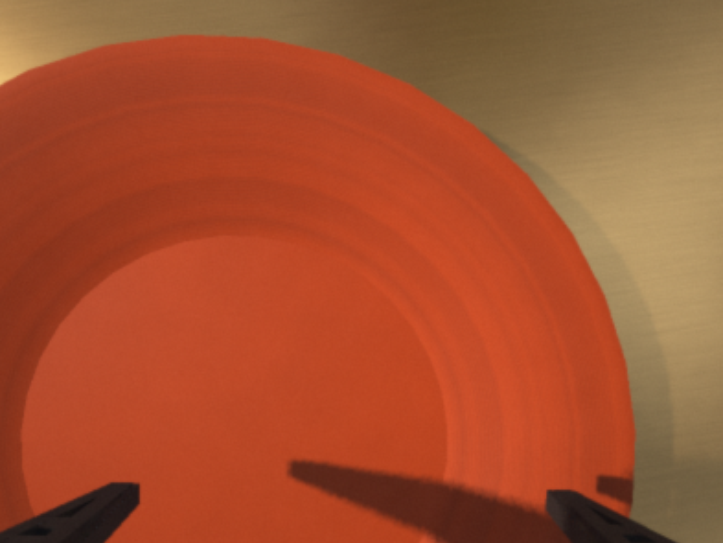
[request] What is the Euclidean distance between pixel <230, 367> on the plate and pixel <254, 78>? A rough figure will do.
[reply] Somewhere around 7 centimeters.
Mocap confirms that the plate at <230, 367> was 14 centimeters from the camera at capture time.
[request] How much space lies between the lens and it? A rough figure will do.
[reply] It's 14 centimeters.
